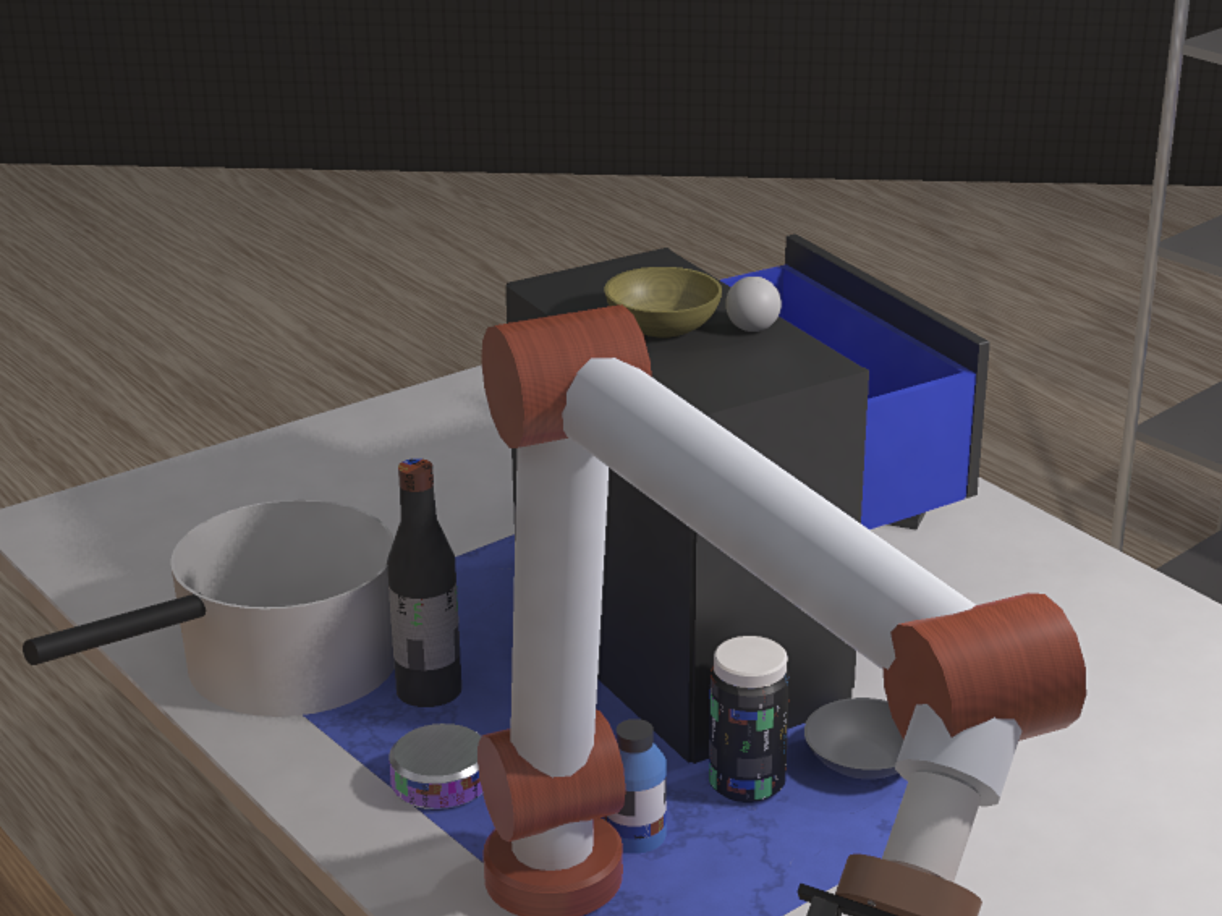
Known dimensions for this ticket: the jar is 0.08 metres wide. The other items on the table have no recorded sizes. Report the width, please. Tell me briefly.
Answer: 0.08 metres wide.
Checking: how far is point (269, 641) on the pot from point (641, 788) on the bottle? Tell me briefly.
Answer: 0.47 metres
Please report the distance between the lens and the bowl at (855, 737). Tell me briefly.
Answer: That's 2.33 metres.
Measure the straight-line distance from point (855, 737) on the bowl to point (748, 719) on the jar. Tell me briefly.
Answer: It comes to 0.2 metres.
